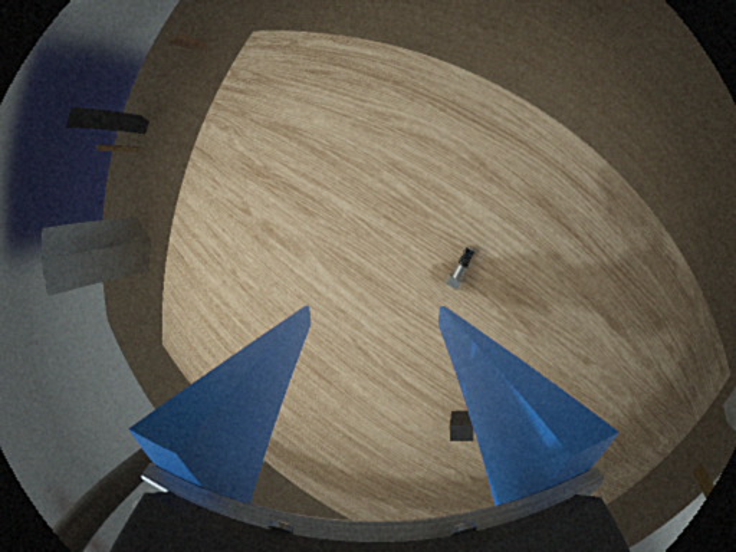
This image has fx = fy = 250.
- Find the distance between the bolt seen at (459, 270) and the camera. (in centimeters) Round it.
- ~22 centimeters.
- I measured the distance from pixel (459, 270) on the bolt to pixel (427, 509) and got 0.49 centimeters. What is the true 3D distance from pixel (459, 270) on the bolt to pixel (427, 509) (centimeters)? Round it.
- That 0.49 centimeters doesn't fit this picture. I'd estimate 45 centimeters.
